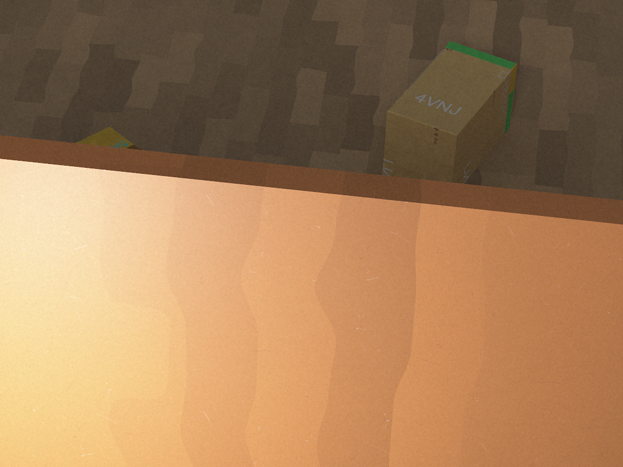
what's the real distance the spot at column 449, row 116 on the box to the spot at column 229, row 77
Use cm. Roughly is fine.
approximately 26 centimetres
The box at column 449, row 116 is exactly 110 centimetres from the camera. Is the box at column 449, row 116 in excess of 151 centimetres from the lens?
no
